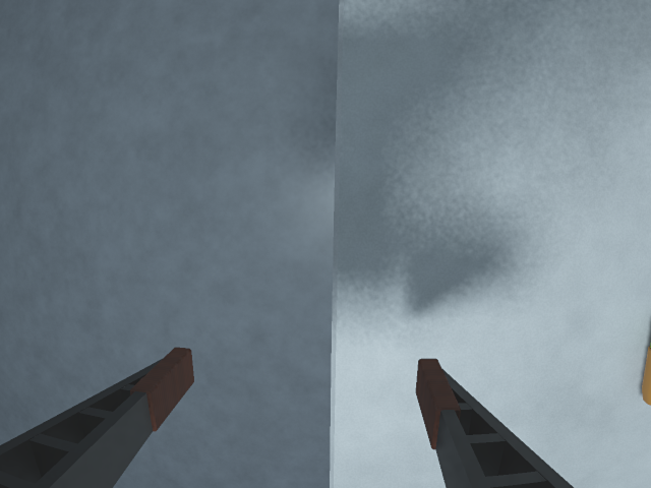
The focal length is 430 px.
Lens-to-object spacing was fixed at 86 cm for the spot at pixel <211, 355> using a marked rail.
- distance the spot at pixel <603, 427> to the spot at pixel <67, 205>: 97.4 cm
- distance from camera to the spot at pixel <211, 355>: 86 cm
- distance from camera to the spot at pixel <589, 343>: 16.7 cm
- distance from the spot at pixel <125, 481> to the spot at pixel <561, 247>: 119.5 cm
